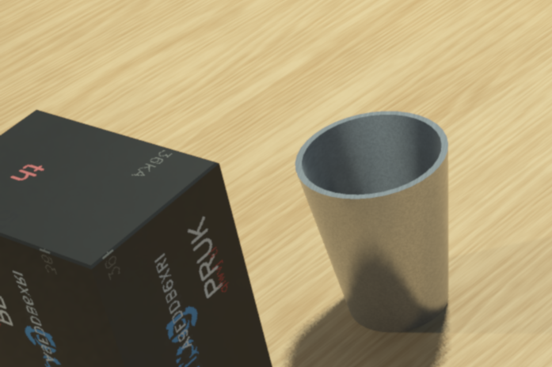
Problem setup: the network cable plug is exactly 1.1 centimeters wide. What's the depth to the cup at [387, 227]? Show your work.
Physical span ≈ 5.9 cm
Endpoints: (315, 222), (447, 220)
Apparent span = sqrt((447 - 315)^2 + (222 - 220)^2) = 132 px
Focal length ≈ 1510 px
Distance = focal length * physical span / apparent span = 1510 * 5.9 / 132 = 67.5 cm
